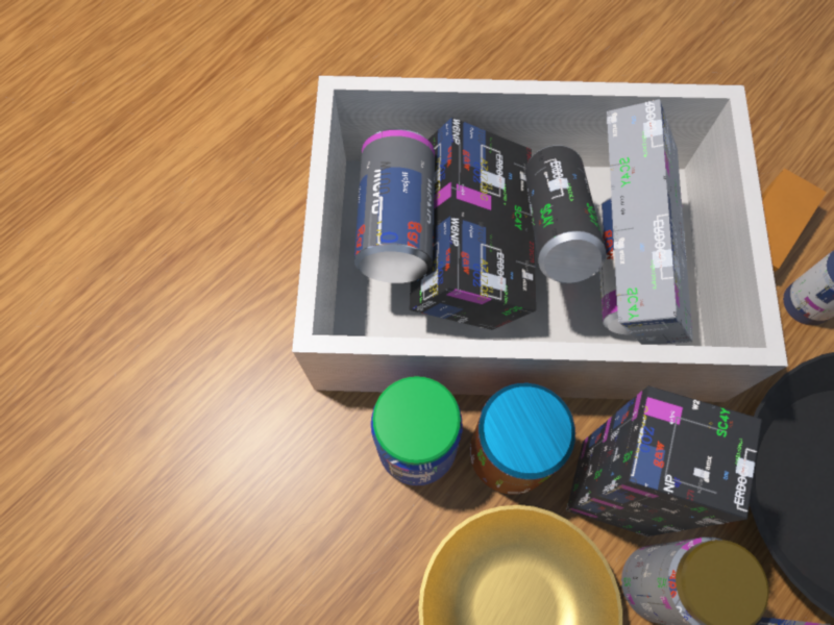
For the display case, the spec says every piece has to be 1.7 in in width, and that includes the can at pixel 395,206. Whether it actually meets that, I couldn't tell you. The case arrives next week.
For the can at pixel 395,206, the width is 2.5 in.
